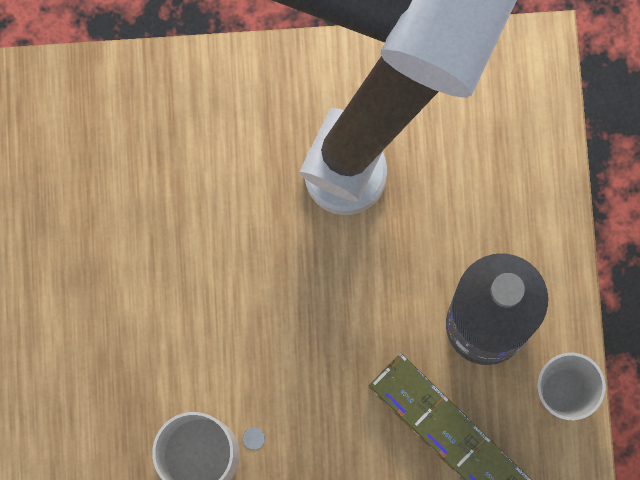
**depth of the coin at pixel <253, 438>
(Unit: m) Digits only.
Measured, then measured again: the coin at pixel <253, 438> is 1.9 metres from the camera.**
1.9

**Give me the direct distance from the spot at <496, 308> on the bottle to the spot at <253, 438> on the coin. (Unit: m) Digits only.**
0.38

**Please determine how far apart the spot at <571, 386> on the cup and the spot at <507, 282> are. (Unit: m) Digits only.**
0.32

